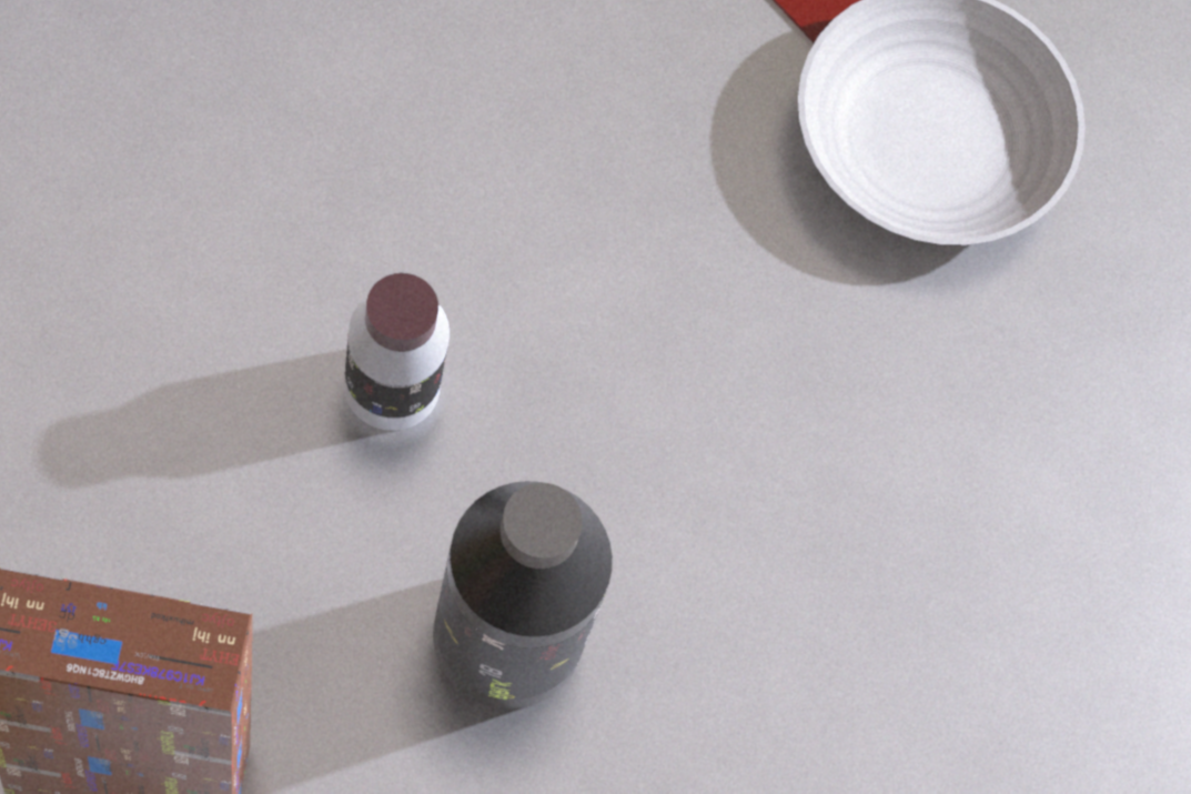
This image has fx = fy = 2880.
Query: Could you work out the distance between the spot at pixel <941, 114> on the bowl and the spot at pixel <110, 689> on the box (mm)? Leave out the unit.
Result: 523
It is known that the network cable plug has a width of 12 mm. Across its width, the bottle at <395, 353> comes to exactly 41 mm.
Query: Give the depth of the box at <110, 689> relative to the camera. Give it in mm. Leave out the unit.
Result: 1014
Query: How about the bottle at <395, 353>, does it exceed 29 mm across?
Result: yes
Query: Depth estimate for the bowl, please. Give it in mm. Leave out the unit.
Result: 1344
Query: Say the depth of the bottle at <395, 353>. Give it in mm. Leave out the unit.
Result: 1197
